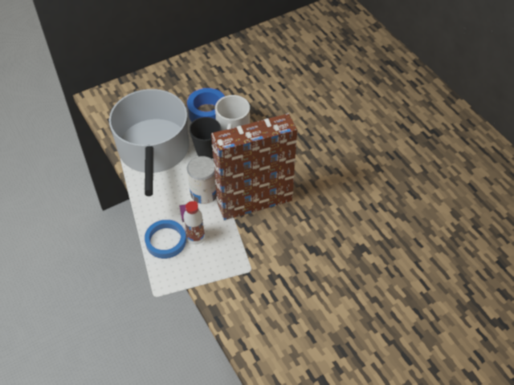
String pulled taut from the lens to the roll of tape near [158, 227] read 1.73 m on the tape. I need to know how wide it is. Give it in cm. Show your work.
Distance from the camera = 173.0 cm (as stated)
Edges: (146, 243), (185, 234)
Size in pixels = sqrt((185 - 146)**2 + (243 - 234)**2) = 40 px
Focal length ~ 660 px
Actual size = distance from the camera * size in pixels / focal length = 173.0 * 40 / 660 = 10.5 cm
